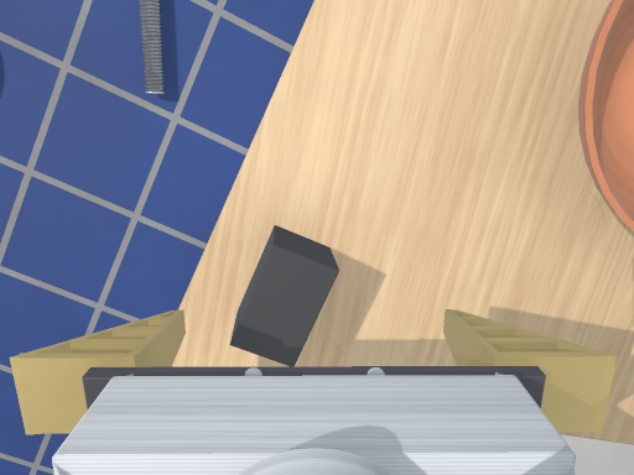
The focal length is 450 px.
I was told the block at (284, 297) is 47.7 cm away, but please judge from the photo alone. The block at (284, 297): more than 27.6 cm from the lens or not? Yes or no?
no
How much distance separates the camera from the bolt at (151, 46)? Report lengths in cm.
18.5
